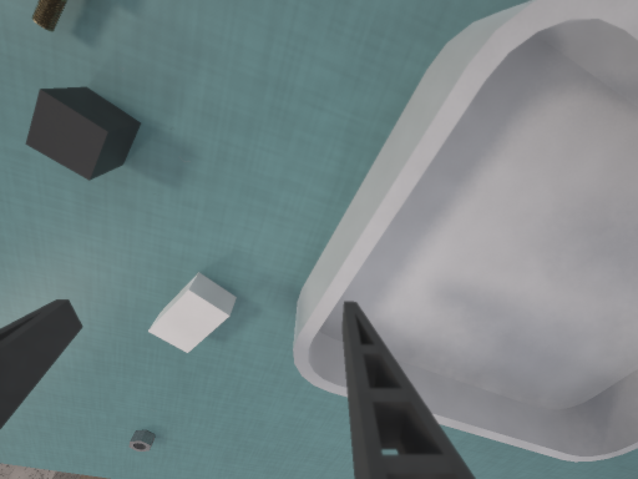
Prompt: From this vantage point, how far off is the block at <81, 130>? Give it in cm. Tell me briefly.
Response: The camera is 10.2 cm from the block at <81, 130>.

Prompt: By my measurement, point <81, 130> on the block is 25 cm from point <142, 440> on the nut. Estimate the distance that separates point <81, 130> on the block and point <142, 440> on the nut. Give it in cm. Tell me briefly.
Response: It's 25 cm.

